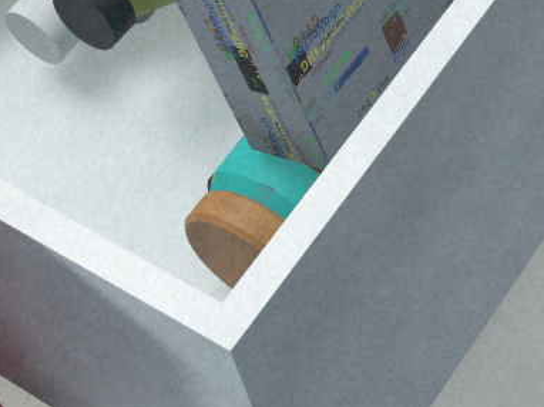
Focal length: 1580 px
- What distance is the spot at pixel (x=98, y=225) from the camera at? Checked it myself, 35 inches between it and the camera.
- The depth is 35 inches.
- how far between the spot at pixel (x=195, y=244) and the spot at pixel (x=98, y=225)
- 3.5 inches
